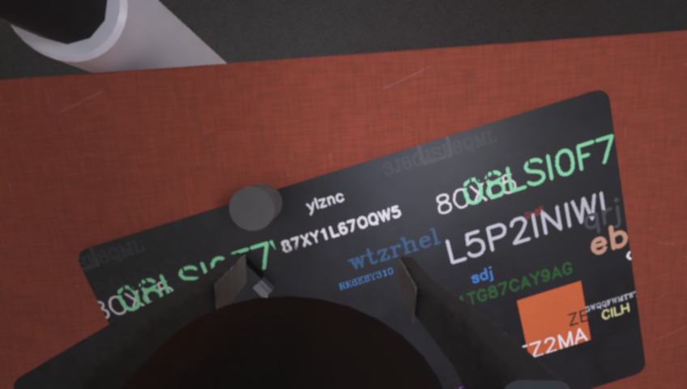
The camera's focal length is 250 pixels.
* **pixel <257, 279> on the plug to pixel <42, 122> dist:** 22 centimeters
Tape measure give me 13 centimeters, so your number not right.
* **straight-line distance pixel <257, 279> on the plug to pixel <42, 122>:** 13 centimeters
